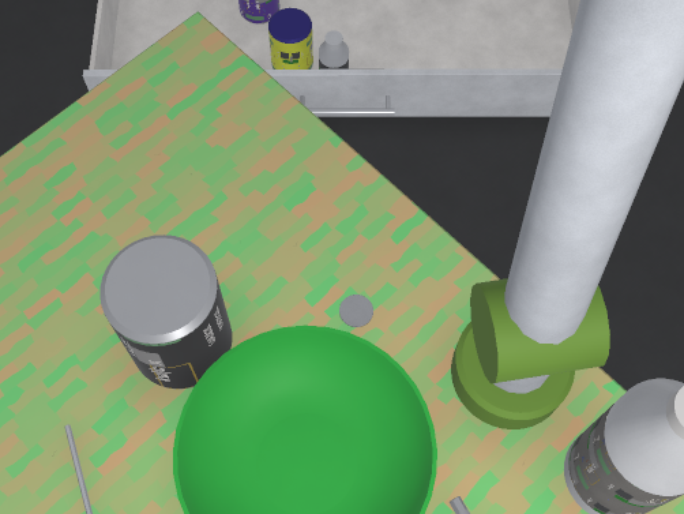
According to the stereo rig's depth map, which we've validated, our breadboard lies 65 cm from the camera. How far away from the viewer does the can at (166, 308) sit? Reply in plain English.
Its depth is about 57 cm.
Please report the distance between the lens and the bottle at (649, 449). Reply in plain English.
I'd say 51 cm.
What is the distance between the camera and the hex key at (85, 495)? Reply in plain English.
I'd estimate 63 cm.
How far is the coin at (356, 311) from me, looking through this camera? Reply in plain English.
About 69 cm.
